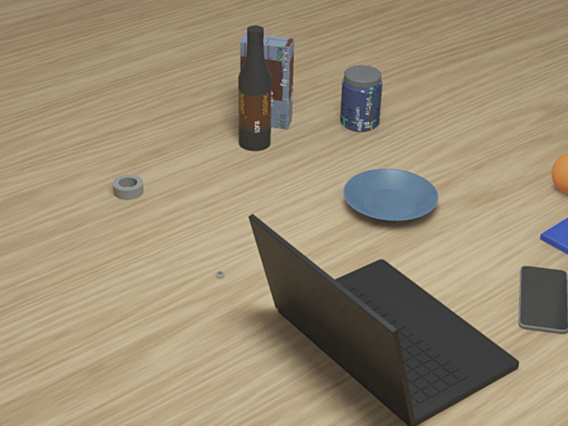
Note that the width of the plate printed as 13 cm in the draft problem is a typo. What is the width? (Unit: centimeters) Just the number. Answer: 16
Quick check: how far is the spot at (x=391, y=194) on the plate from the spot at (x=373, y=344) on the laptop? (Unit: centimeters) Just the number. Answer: 57
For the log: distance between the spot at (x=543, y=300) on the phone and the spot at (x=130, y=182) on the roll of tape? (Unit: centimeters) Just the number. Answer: 73
